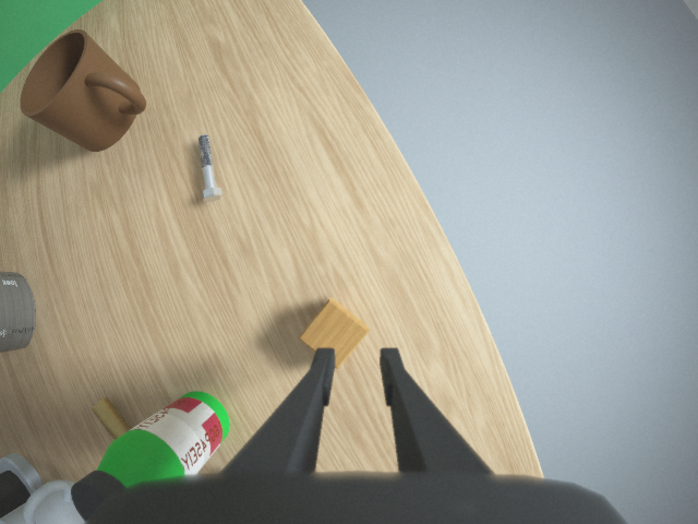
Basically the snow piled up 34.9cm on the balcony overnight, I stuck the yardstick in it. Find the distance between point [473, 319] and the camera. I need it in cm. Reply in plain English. 20.7cm from the camera.
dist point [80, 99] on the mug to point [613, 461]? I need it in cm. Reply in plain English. About 202.5cm apart.
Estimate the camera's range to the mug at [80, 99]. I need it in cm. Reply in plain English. Close to 15.4cm.
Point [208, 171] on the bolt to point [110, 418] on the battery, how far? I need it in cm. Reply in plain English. About 19.9cm apart.
